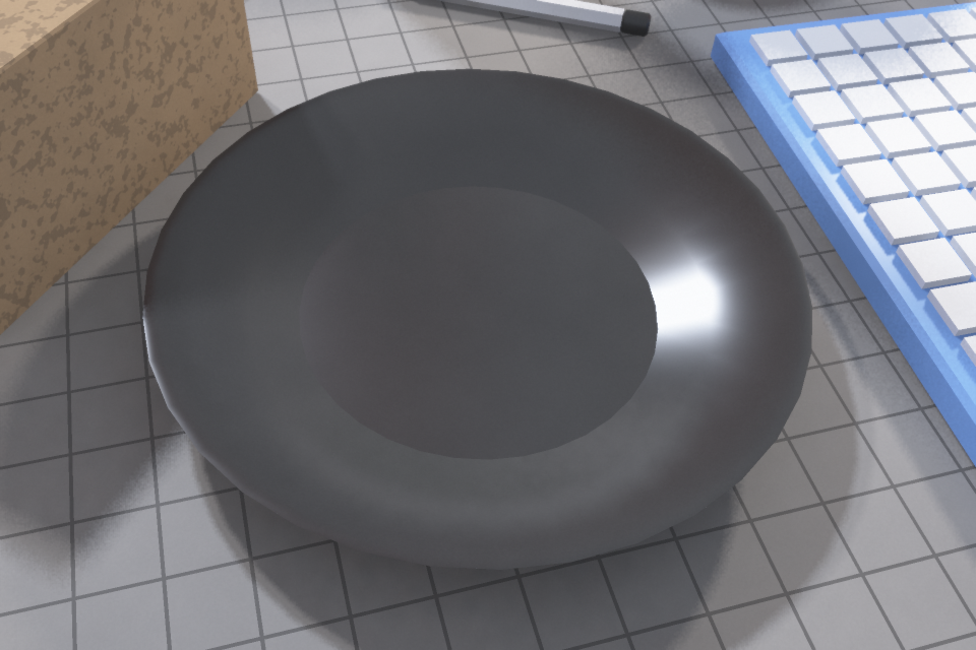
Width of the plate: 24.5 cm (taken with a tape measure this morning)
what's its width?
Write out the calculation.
Real size ≈ 24.5 cm (given)
Answer: 24.5 cm
